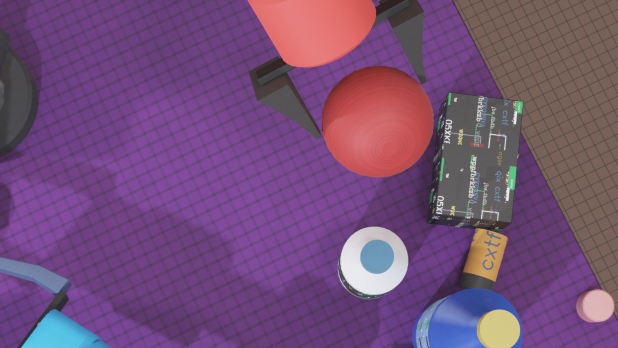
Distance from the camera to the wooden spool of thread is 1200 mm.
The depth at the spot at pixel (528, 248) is 1196 mm.
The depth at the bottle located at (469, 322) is 948 mm.
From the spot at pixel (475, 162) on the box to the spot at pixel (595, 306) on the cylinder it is 187 mm.
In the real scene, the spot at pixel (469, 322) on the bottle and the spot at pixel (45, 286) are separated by 383 mm, point to point.
